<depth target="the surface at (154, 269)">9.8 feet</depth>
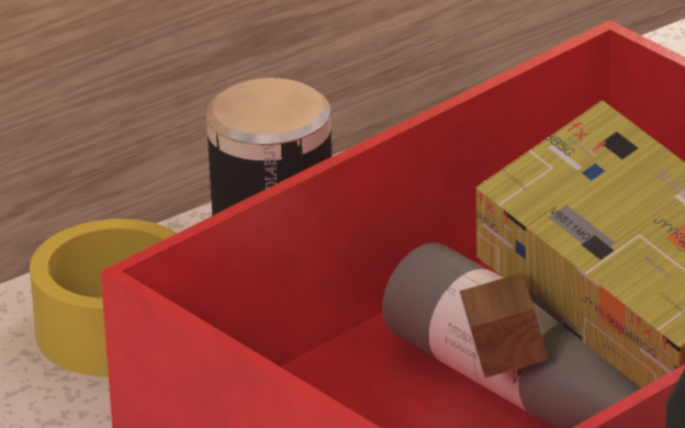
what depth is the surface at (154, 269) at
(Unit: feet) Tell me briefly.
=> It's 9.8 feet away.
